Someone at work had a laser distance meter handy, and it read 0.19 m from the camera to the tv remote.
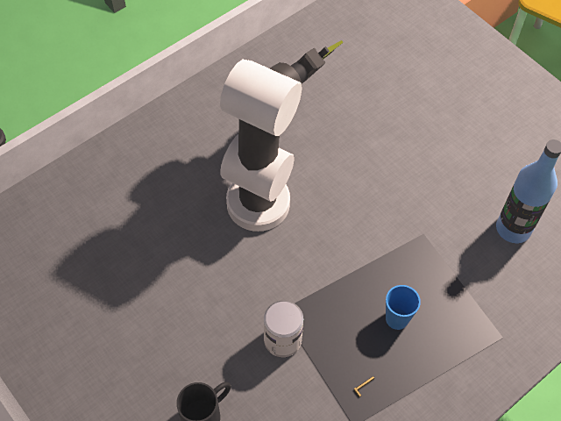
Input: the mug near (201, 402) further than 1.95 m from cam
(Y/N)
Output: N
